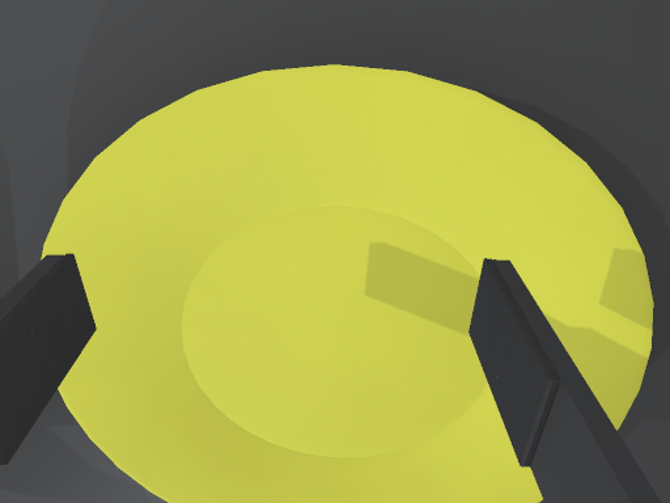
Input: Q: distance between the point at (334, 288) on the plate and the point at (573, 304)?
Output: Approx. 0.092 m
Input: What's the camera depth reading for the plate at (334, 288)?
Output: Approx. 0.192 m
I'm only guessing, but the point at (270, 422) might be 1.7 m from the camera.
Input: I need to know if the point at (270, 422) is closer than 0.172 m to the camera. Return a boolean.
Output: False
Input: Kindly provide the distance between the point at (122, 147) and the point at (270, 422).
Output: Approx. 0.146 m
